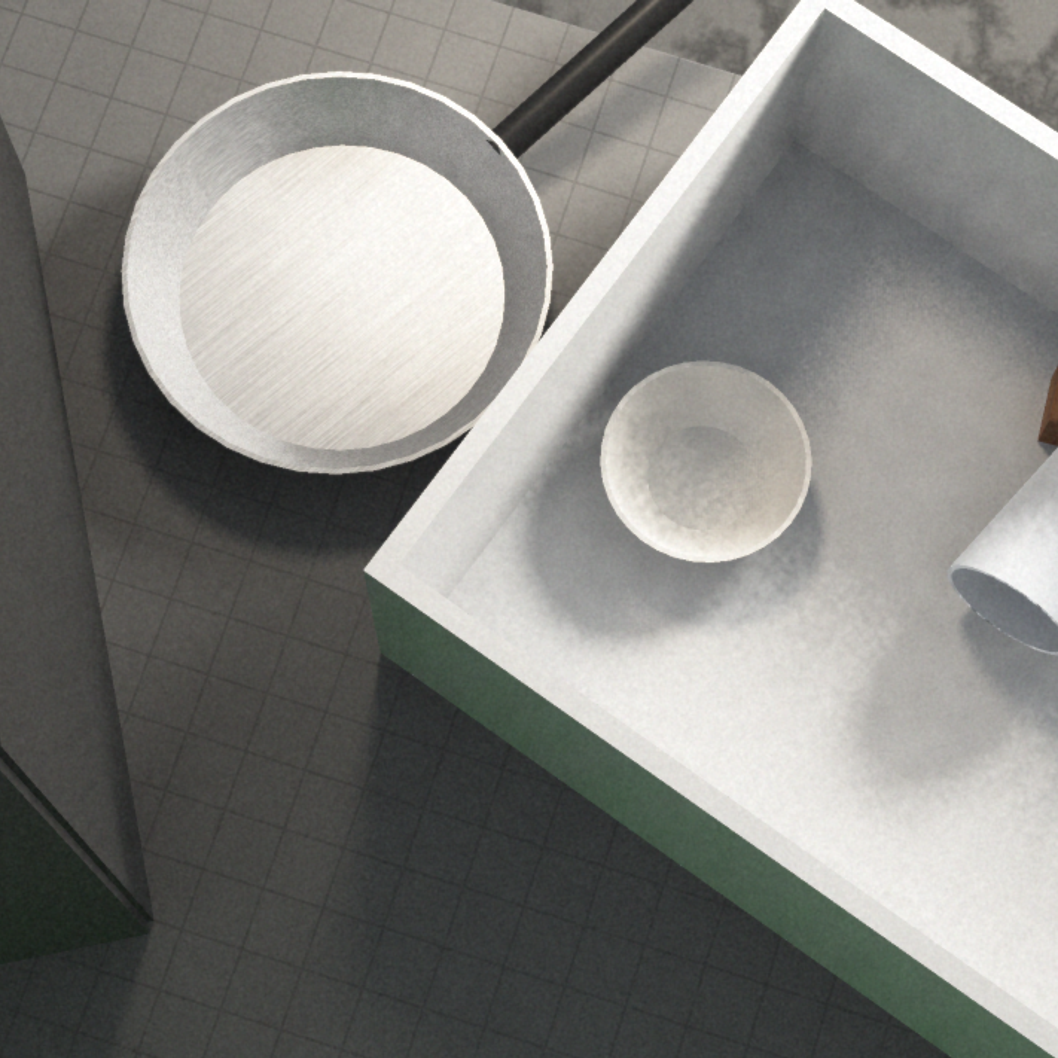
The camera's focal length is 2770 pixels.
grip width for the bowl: 0.12 meters
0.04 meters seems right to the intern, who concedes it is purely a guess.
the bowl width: 0.12 meters
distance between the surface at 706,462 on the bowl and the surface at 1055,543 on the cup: 0.21 meters
